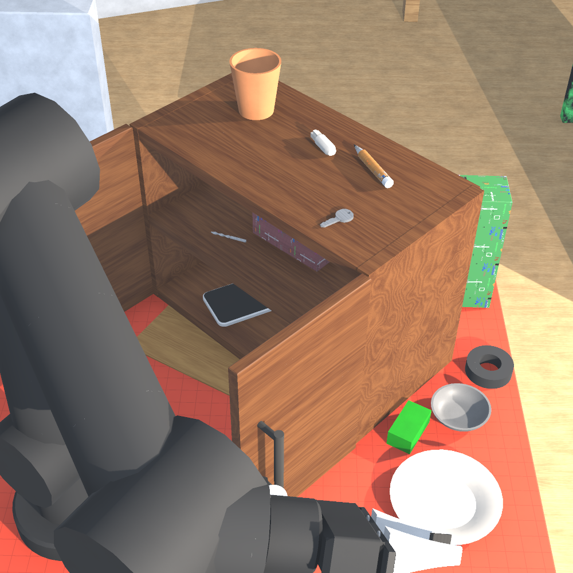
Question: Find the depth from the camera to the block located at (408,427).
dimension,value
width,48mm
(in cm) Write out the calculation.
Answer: Real span ≈ 4.8 cm (given)
Opposite edges: (396, 419), (421, 434)
Span in the image = √((421 - 396)² + (434 - 419)²) = 29 px
Focal length ≈ 930 px
Depth = focal length × real span / span in the image = 930 × 4.8 / 29 = 153.9 cm
